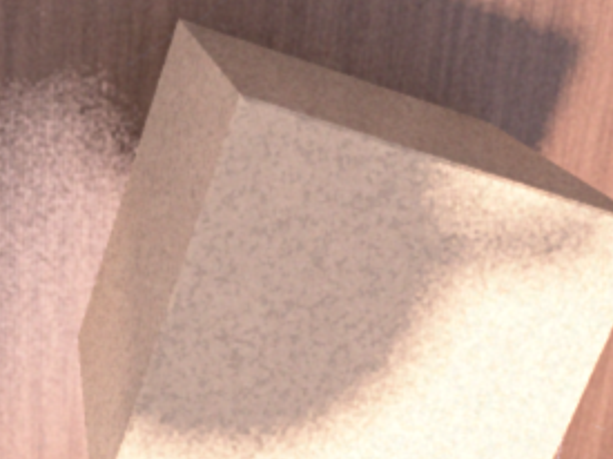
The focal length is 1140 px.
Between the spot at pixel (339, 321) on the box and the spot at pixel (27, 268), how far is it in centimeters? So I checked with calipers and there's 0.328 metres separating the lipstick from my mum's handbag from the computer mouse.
11.4 cm.

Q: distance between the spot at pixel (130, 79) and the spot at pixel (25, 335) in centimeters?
7.5 cm.

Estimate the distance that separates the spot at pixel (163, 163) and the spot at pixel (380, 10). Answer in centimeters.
8.1 cm.

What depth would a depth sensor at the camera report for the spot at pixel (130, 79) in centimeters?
29.3 cm.

